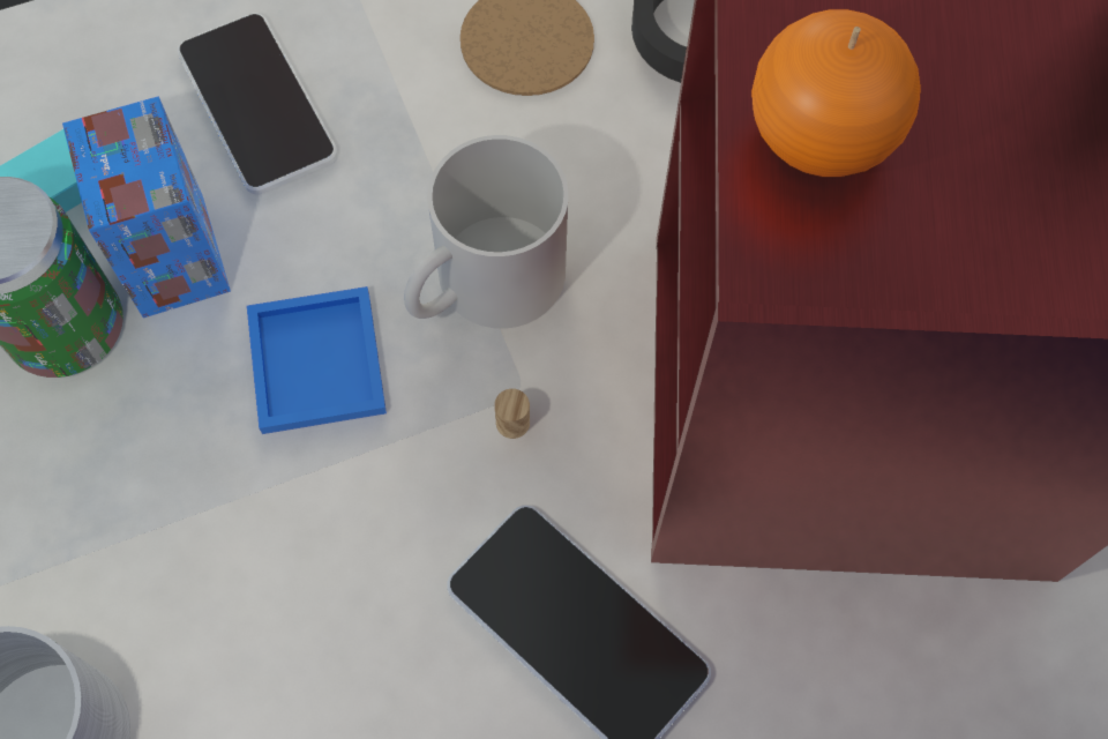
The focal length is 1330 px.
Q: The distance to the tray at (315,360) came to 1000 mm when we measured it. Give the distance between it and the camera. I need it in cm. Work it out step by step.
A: Depth = 100.0 cm (as stated)
So the depth is 100.0 cm.
